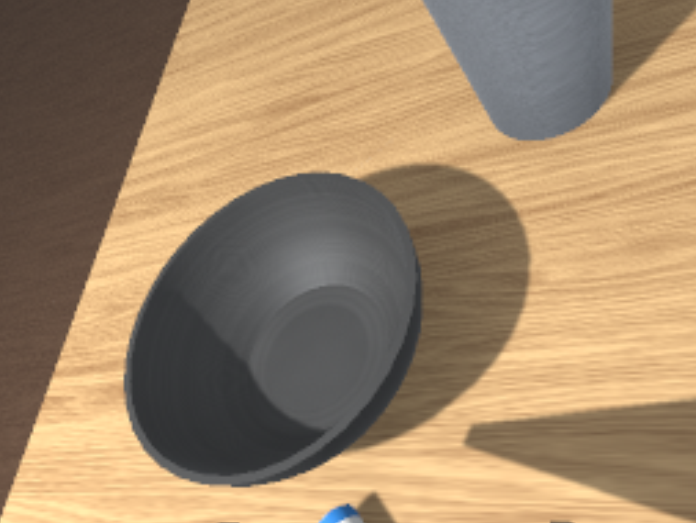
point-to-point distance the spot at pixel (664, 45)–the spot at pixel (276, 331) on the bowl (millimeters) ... 199
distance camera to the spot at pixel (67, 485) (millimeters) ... 274
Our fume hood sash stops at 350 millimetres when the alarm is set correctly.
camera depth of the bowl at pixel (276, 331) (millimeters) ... 256
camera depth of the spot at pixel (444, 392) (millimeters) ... 208
